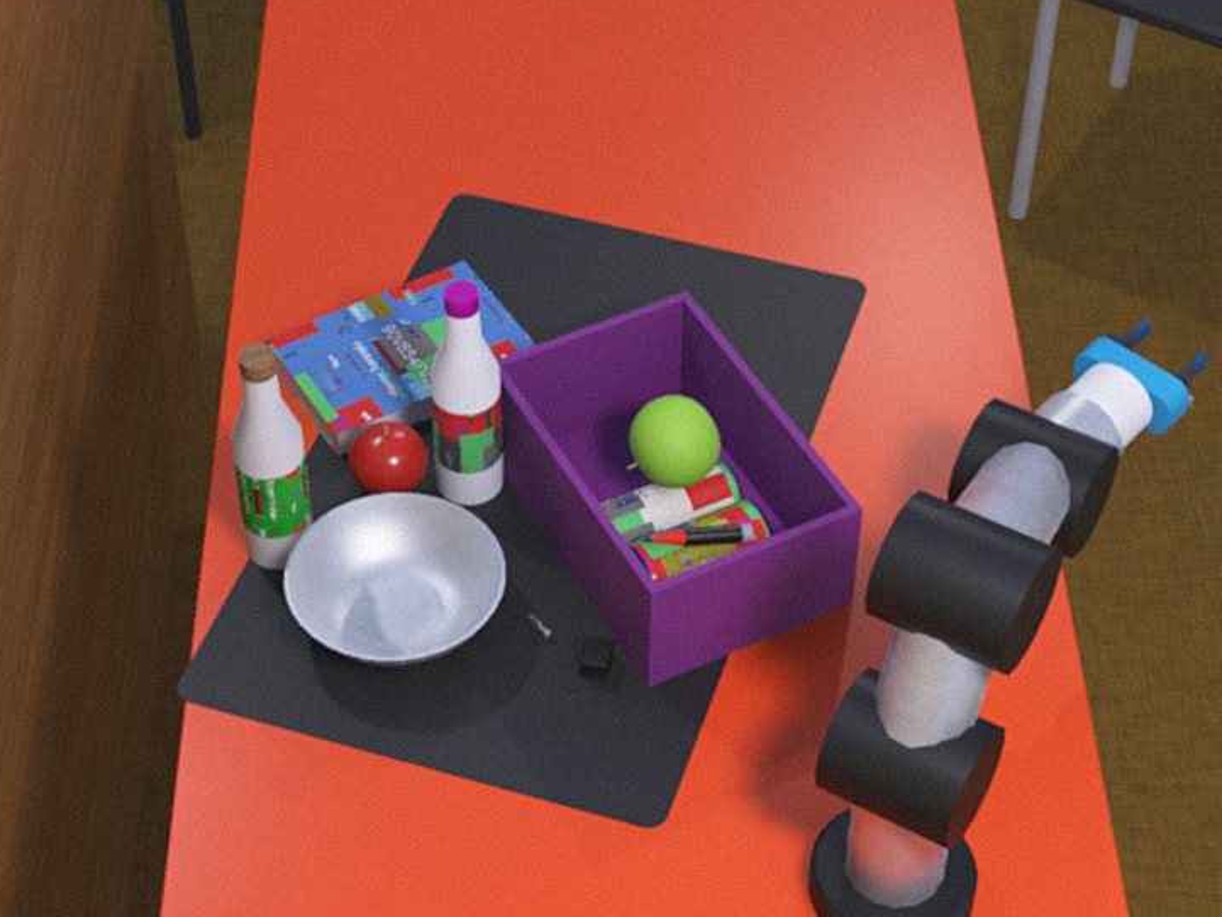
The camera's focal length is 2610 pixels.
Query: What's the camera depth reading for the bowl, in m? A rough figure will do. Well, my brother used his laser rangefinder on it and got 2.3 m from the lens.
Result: 2.3 m
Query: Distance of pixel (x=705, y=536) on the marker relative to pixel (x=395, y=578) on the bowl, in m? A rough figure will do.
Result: 0.3 m
